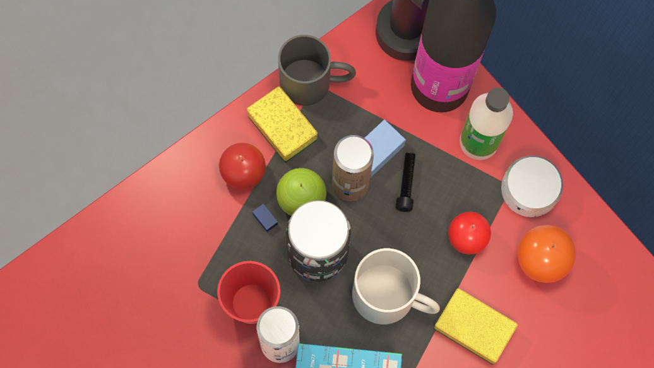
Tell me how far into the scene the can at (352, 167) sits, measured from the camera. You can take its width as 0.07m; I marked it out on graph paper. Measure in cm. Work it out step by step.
Real size ≈ 7.0 cm (as stated)
Edge pixels: (333, 166), (371, 169)
Size in pixels = sqrt((371 - 333)^2 + (169 - 166)^2) = 38 px
Focal length ≈ 1050 px
Distance = focal length * real size / size in pixels = 1050 * 7.0 / 38 = 193.4 cm
